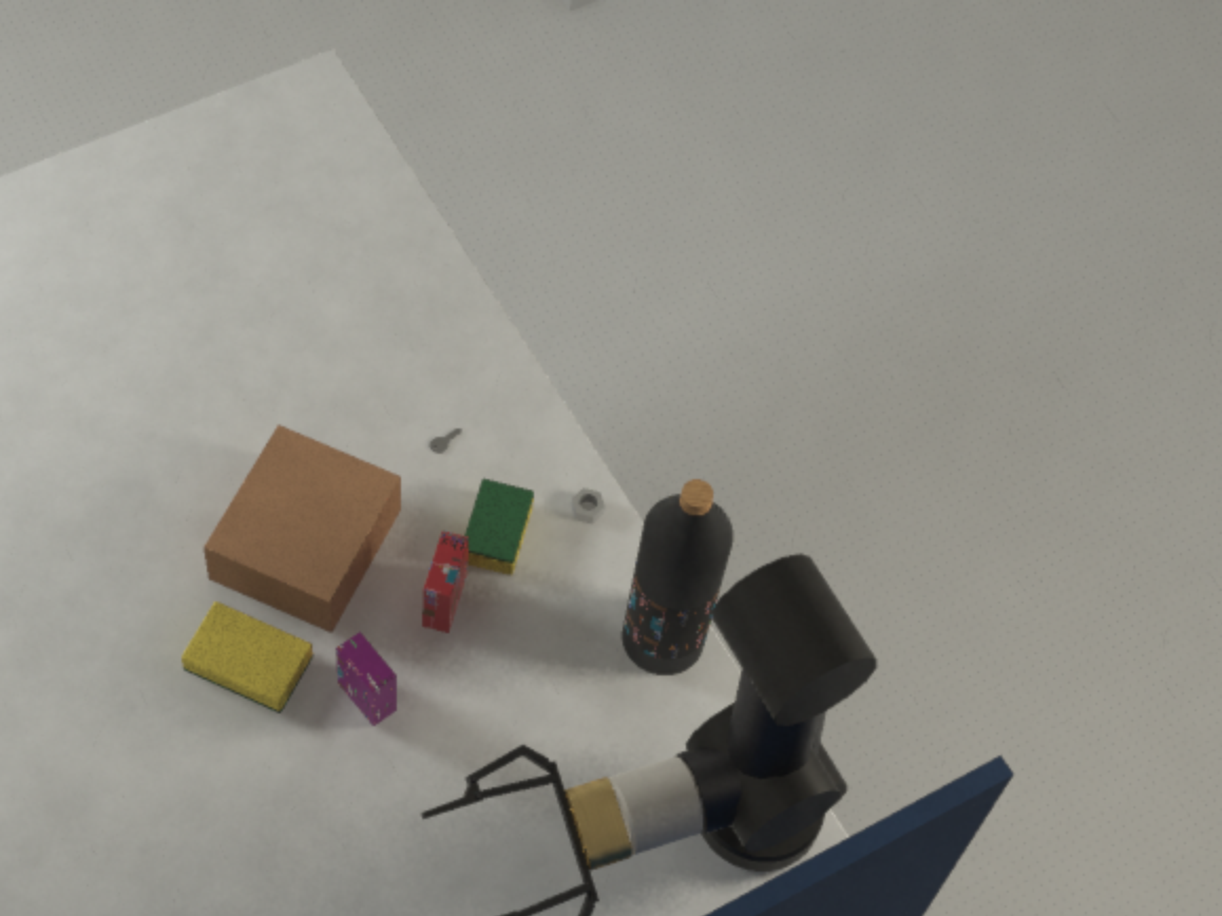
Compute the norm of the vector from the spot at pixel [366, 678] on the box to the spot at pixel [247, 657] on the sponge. I get 0.14 m.
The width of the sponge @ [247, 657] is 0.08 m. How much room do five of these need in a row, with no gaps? It works out to 0.4 m.
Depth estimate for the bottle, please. It's 2.18 m away.
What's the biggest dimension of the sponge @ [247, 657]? It's 0.12 m long.
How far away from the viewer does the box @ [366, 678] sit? The depth is 2.25 m.
